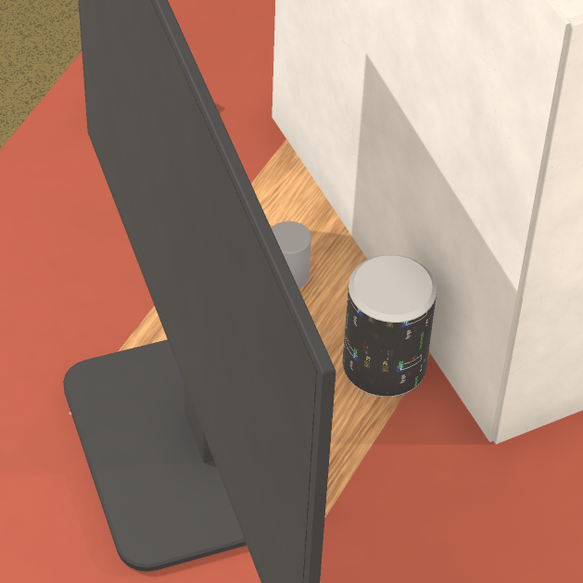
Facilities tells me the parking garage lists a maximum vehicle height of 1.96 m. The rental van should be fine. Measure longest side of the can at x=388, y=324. Looks like 0.13 m.
